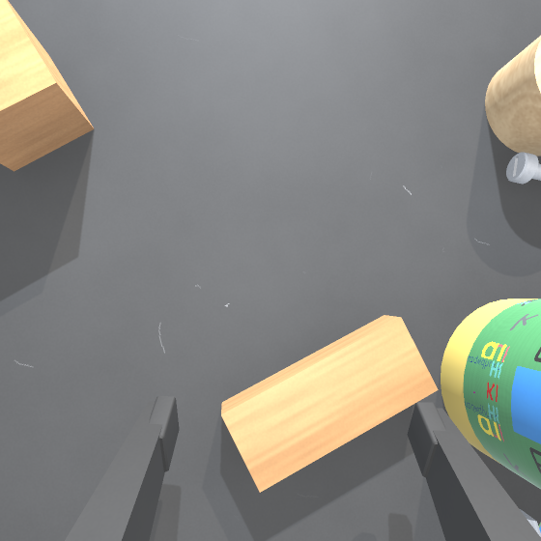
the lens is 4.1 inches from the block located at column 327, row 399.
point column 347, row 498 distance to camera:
4.5 inches
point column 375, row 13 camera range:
4.9 inches
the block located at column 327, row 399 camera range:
4.1 inches
